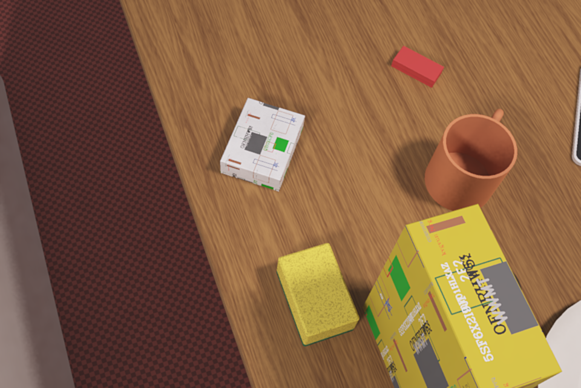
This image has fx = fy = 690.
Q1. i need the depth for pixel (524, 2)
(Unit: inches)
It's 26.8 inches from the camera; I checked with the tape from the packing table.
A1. 26.8

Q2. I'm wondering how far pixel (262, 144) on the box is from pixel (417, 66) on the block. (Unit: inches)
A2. 6.6

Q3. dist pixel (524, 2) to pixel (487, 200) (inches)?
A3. 9.2

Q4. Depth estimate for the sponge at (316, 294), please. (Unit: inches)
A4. 19.6

